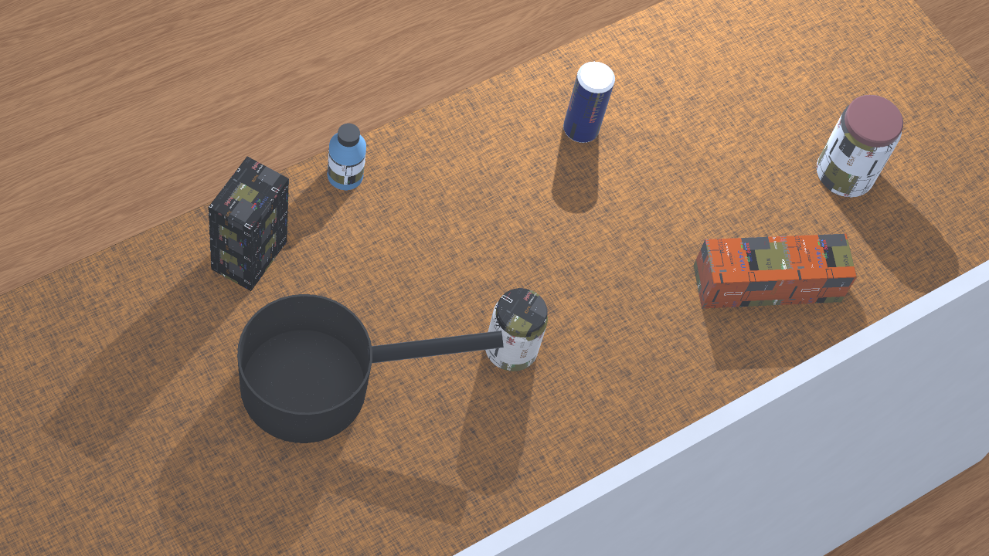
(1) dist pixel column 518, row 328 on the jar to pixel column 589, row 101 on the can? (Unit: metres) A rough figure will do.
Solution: 0.4 m
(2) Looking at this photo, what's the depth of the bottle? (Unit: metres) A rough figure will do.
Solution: 2.3 m
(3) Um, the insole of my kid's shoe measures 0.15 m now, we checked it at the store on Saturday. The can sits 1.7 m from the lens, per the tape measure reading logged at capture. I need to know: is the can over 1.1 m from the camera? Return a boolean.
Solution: true
